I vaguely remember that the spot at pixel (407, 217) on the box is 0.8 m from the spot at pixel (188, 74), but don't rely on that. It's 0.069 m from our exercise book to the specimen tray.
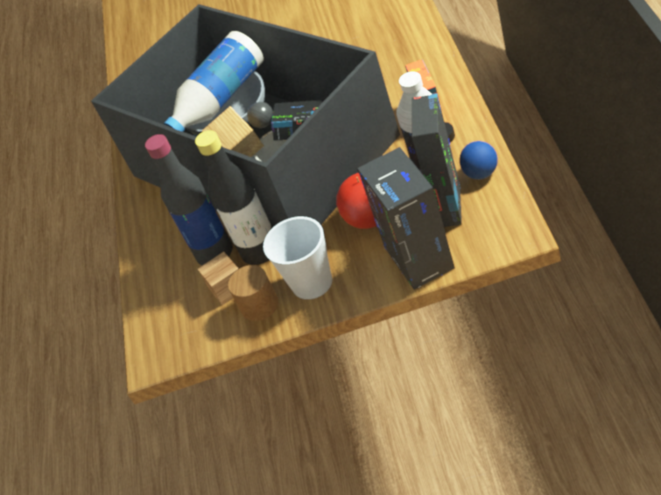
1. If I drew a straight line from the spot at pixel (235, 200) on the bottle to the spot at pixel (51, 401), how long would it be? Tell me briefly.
The distance is about 1.1 m.
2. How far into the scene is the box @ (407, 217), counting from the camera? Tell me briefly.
Roughly 1.3 m.
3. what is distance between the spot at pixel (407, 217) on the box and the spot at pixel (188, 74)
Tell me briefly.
I get 0.6 m.
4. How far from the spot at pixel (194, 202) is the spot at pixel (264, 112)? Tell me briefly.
About 0.2 m apart.
